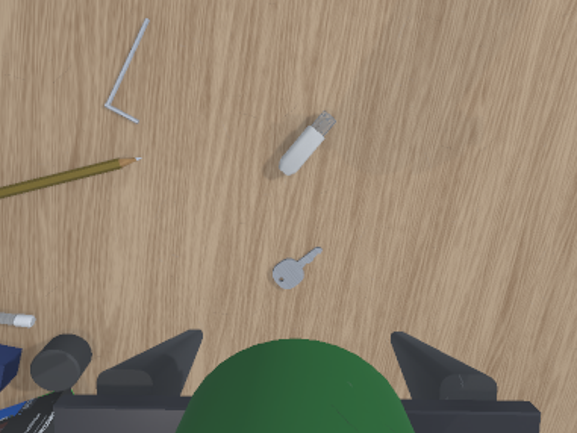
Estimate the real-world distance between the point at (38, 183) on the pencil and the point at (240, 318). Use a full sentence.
In the real scene, the point at (38, 183) on the pencil and the point at (240, 318) are separated by 181 mm, point to point.
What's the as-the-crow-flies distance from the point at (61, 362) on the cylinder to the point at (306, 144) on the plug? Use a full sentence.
Measured in 3D, the distance from the point at (61, 362) on the cylinder to the point at (306, 144) on the plug is 243 mm.
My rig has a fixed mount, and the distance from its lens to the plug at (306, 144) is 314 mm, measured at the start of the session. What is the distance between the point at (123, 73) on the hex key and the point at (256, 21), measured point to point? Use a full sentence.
The point at (123, 73) on the hex key and the point at (256, 21) are 108 mm apart.
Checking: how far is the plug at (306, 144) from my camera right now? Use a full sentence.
The distance from the camera to the plug at (306, 144) is 314 mm.
